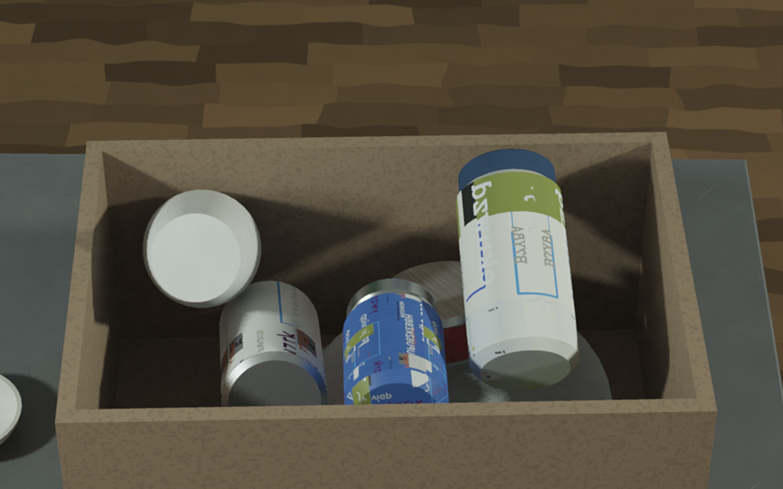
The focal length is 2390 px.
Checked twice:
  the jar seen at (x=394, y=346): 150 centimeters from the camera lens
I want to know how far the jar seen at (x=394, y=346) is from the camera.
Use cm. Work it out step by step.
Distance = 150.0 cm, as given
Answer: 150.0 cm
